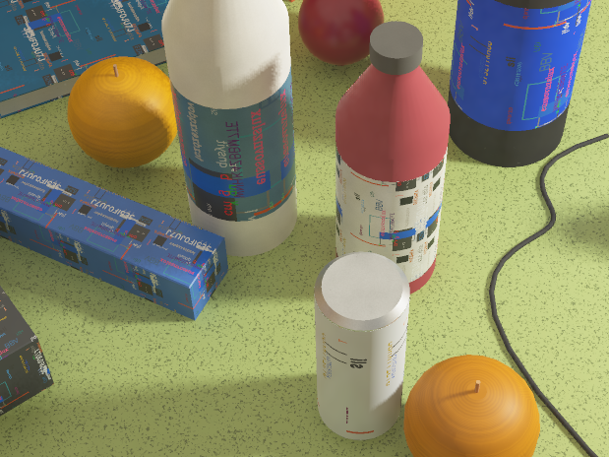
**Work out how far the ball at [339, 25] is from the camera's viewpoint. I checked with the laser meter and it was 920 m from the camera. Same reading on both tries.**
It looks closer to 925 millimetres, so I'd double-check that 920 m.

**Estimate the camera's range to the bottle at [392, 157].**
724 millimetres

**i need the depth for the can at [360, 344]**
682 millimetres

